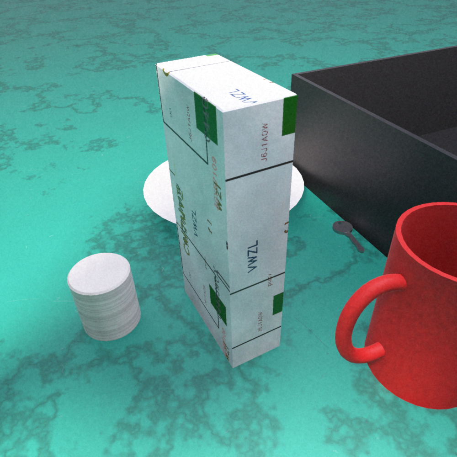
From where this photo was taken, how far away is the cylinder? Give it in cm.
29.4 cm
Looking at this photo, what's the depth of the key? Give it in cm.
41.9 cm
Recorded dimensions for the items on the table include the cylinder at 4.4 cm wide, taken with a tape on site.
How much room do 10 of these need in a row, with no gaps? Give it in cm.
44 cm
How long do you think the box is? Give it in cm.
20.6 cm
